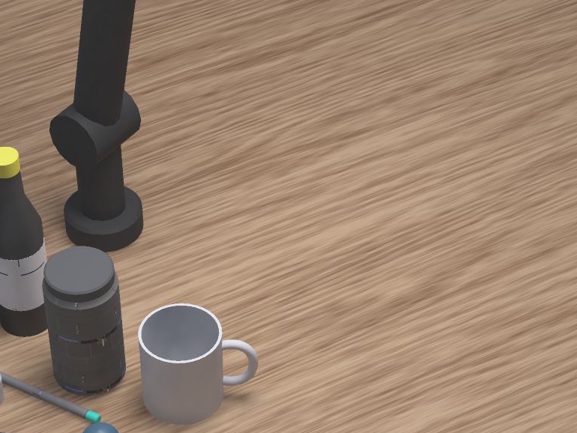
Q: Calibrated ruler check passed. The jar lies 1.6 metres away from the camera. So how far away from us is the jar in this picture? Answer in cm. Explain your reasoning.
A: Depth ≈ 160.0 cm (from the question)
There's nothing to calculate: the depth is 160.0 cm.
